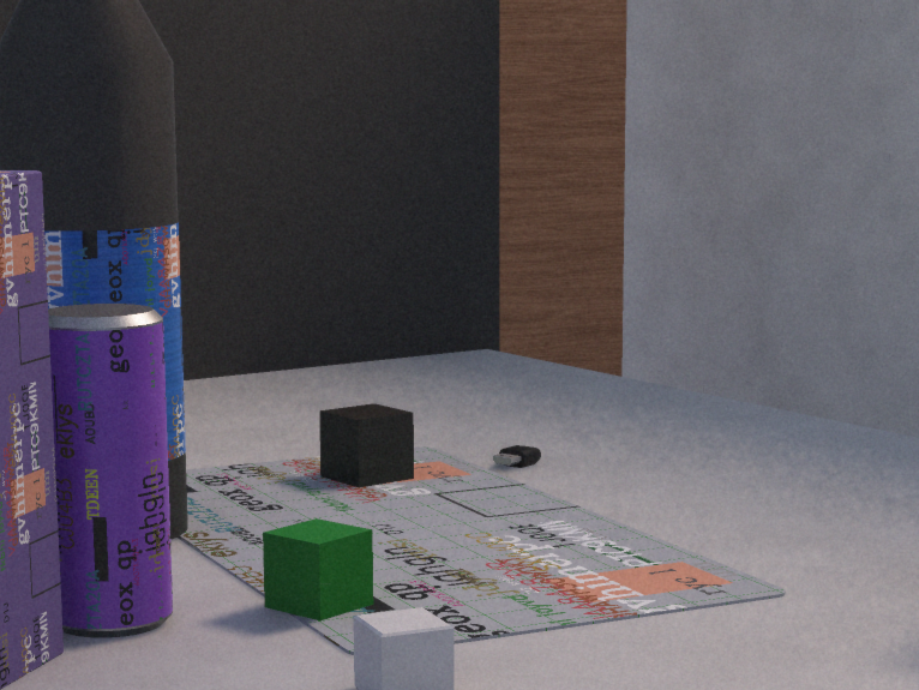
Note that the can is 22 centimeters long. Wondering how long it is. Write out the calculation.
Real size = 22.0 cm (from the question)
So the length is 22.0 cm.
